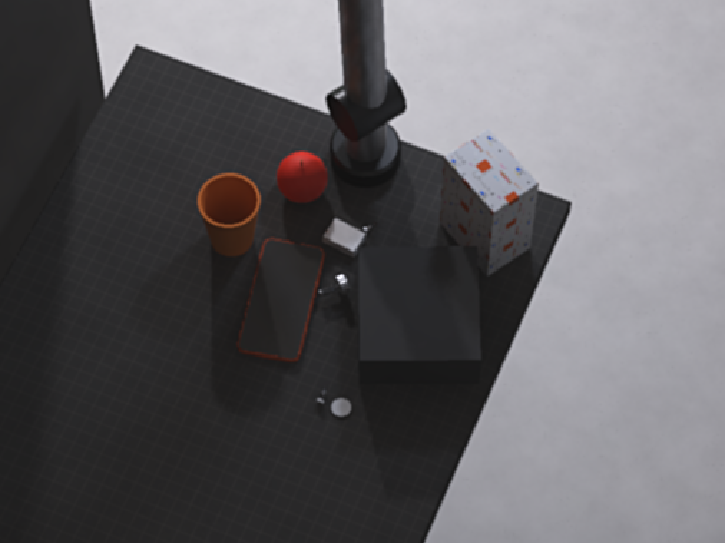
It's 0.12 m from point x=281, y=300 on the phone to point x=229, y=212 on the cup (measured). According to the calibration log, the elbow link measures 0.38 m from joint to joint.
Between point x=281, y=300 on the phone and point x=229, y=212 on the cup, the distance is 0.12 m.
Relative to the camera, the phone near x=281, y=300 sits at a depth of 2.67 m.
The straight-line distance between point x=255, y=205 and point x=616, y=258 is 0.87 m.
